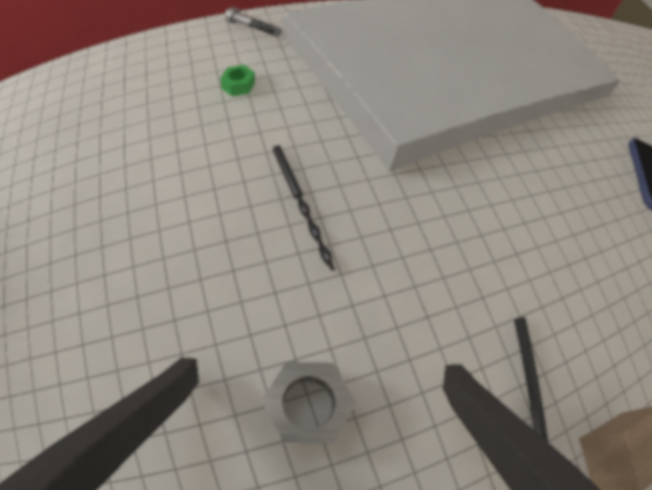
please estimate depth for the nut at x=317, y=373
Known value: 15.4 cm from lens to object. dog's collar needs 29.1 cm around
15.4 cm

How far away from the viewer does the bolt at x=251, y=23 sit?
~26.8 cm

